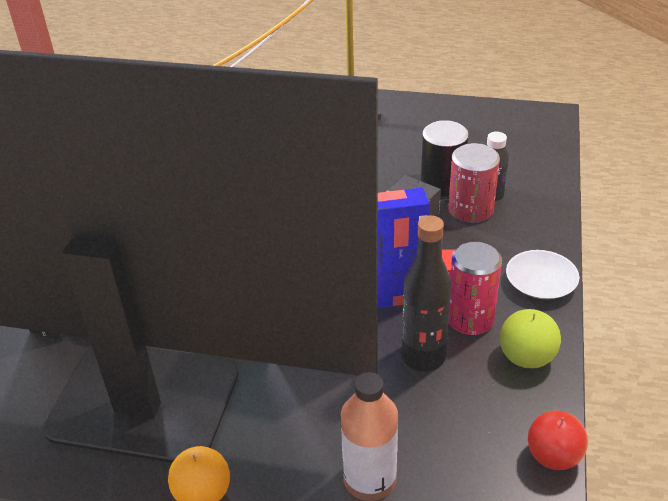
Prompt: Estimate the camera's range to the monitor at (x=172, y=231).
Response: 34.2 in

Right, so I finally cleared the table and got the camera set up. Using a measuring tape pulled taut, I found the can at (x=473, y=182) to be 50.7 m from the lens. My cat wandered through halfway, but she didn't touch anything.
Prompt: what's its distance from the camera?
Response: It looks closer to 50.7 in, so I'd double-check that 50.7 m.

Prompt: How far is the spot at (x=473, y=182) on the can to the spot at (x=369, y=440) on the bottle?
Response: 21.1 in

